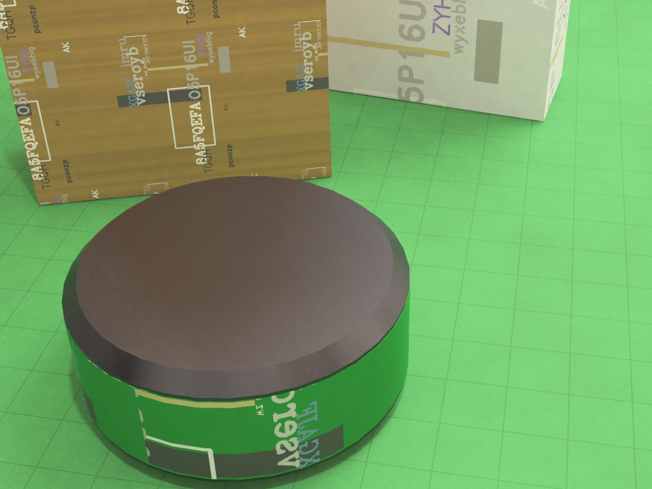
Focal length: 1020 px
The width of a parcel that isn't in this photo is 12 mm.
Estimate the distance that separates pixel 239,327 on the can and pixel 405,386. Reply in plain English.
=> The Euclidean distance from pixel 239,327 on the can to pixel 405,386 measures 54 mm.
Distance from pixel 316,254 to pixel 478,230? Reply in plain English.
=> Pixel 478,230 and pixel 316,254 are 82 mm apart.
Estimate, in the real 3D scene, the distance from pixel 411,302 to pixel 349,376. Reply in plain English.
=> A string stretched from pixel 411,302 to pixel 349,376 would measure 66 mm.
